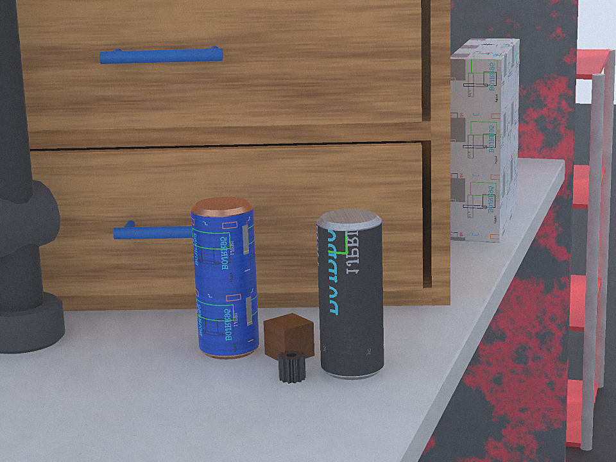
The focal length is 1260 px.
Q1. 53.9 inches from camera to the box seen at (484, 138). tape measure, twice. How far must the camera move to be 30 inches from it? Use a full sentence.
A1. That would be 23.9 inches.

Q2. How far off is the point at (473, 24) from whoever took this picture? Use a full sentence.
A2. Relative to the camera, the point at (473, 24) sits at a depth of 69.3 inches.

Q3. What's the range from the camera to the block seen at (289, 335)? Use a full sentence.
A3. Along the camera's viewing axis, the block seen at (289, 335) is 42.1 inches out.

